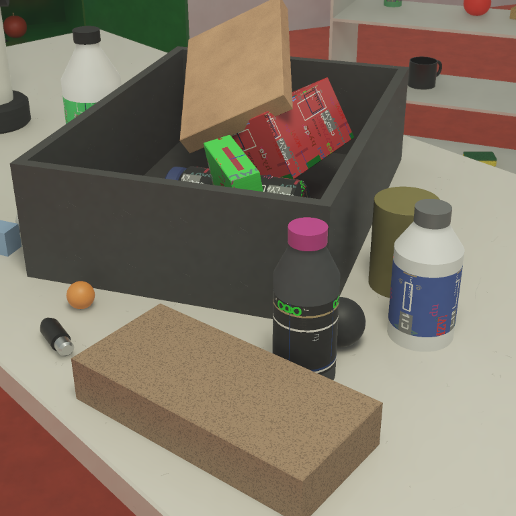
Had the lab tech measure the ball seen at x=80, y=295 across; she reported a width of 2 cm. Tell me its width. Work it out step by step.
Real span = 2.0 cm (given)
No estimate is needed, so the answer is 2.0 cm.
